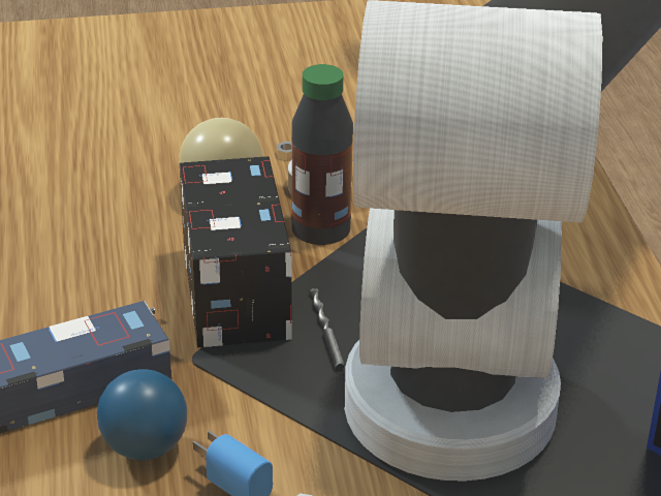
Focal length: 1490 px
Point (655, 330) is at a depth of 105.6 cm.
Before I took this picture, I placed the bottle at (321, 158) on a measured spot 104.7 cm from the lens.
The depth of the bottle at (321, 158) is 104.7 cm.
